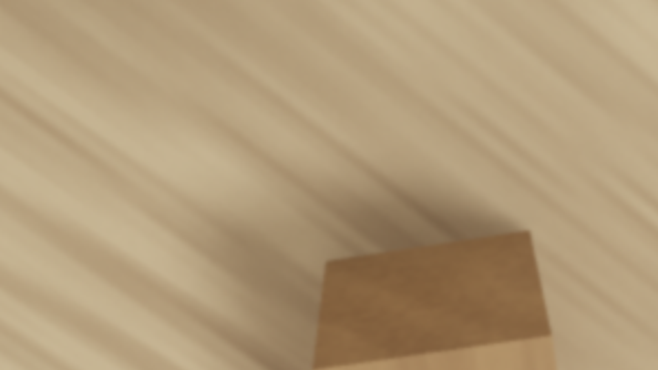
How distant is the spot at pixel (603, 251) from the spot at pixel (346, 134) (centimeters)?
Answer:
4.8 cm
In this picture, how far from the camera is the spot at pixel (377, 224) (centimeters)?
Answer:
21.3 cm
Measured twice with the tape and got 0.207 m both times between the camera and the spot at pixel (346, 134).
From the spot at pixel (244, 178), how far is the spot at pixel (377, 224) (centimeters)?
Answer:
2.3 cm
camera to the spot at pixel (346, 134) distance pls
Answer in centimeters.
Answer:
20.7 cm
